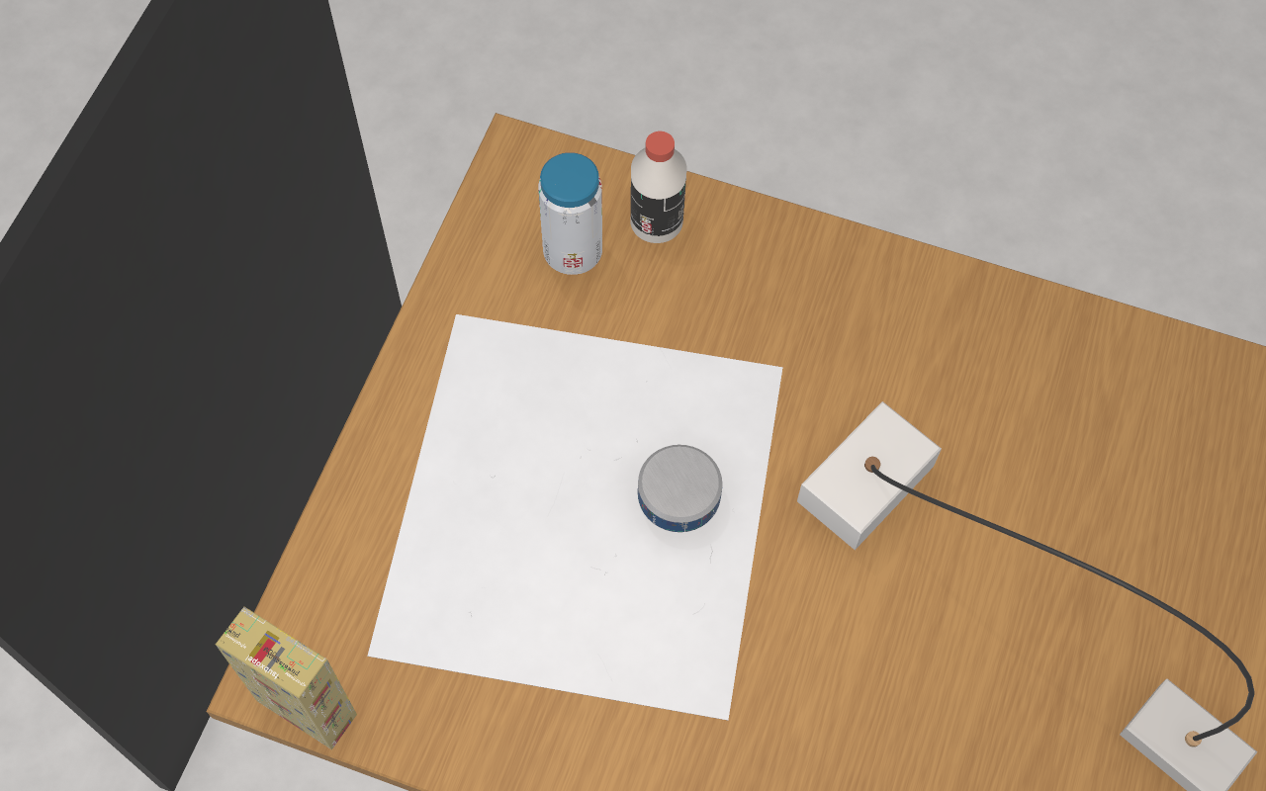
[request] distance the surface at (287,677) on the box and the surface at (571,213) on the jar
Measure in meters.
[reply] Between the surface at (287,677) on the box and the surface at (571,213) on the jar, the distance is 0.56m.
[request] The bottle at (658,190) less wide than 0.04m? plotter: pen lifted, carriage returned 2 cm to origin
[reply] No.
